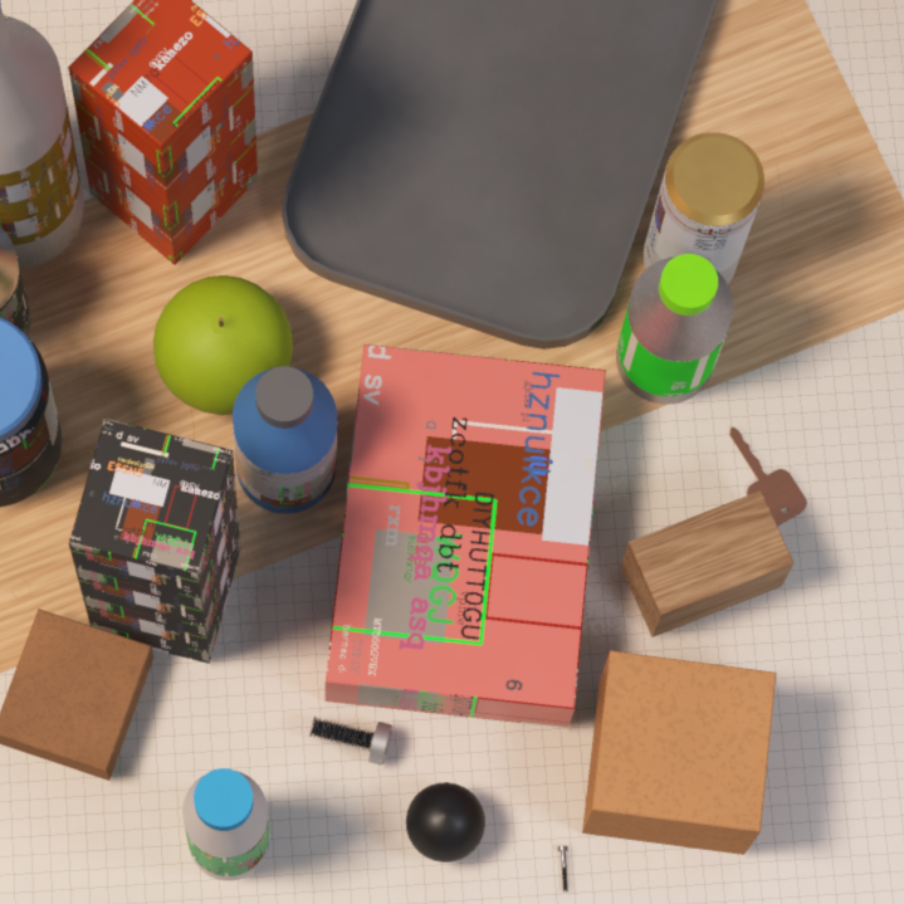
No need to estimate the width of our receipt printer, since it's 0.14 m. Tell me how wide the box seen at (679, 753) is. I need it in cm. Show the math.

Distance ≈ 181.7 cm
Edge pixels: (592, 741), (766, 764)
Apparent span = √((766 − 592)² + (764 − 741)²) = 176 px
Focal length ≈ 3470 px
Real span = distance × apparent span ÷ focal length = 181.7 × 176 ÷ 3470 = 9.2 cm
